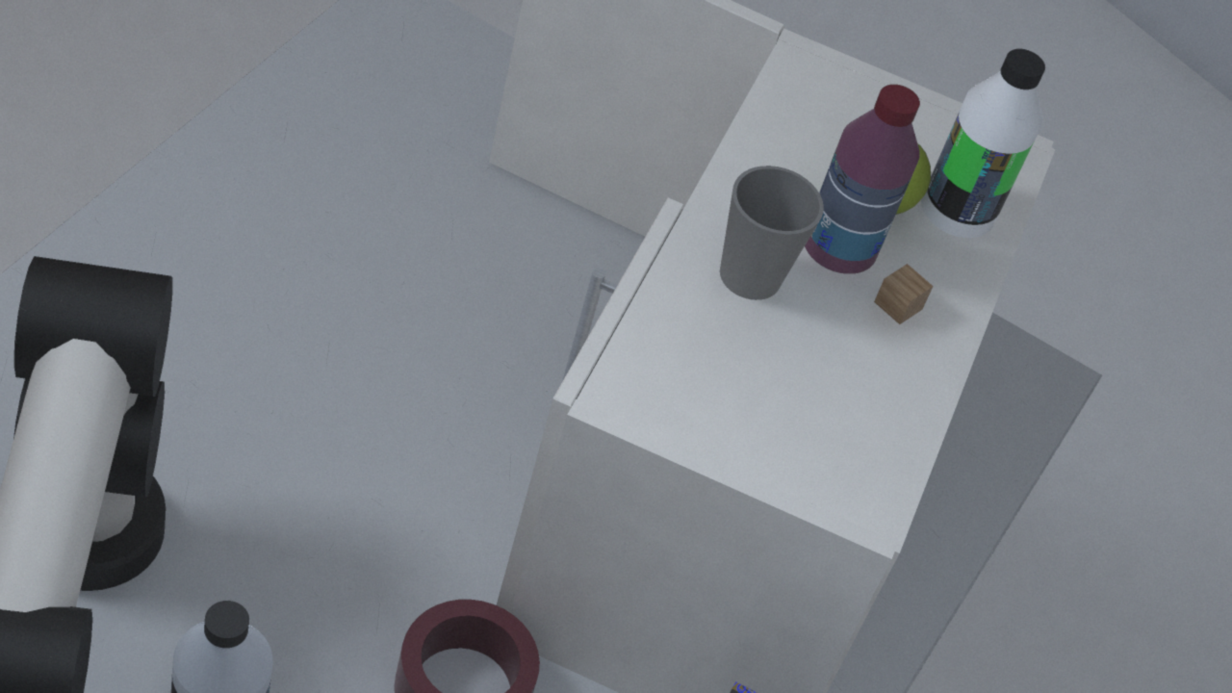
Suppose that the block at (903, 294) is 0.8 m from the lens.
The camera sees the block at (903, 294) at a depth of 0.8 m.
